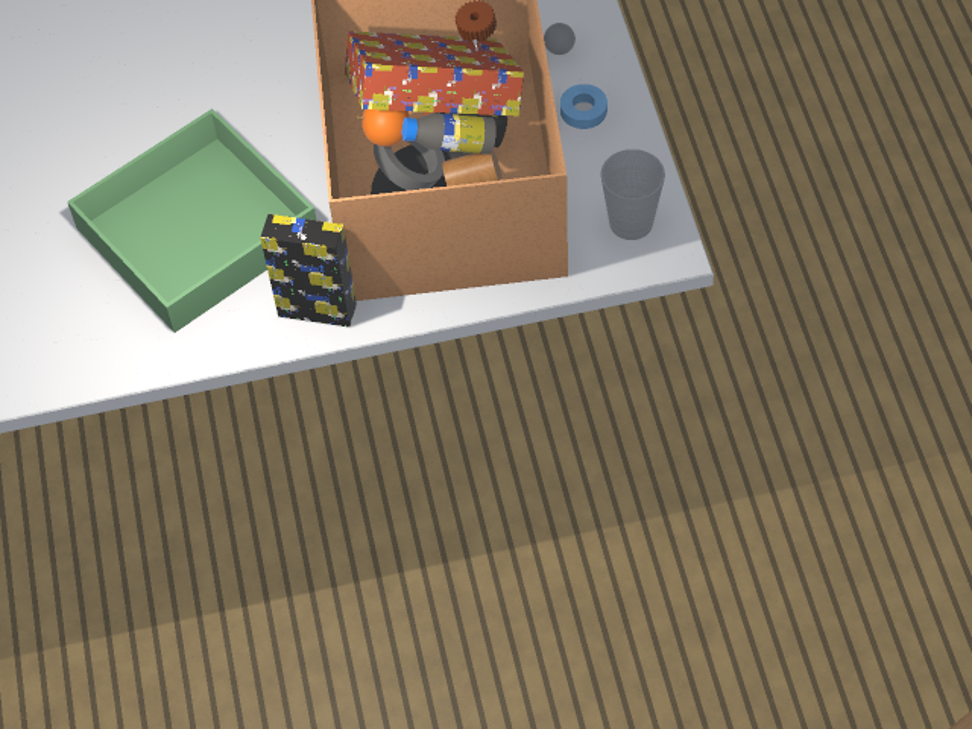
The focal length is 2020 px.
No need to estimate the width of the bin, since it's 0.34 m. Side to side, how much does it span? That's given as 0.34 m.
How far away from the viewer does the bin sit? Depth: 3.68 m.
